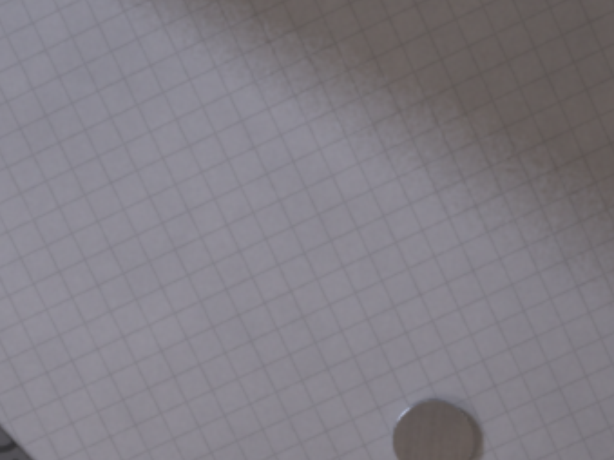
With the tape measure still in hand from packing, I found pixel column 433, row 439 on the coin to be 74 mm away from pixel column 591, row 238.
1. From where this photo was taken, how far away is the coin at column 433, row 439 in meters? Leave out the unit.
0.251
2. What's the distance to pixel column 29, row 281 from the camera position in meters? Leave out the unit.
0.257
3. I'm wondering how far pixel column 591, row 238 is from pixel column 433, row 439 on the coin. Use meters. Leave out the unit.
0.074
